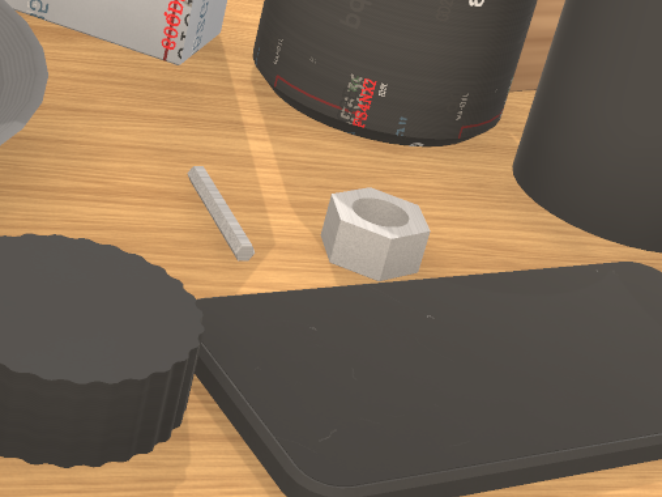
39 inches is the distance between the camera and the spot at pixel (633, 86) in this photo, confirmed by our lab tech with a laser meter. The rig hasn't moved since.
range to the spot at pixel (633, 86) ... 39 inches
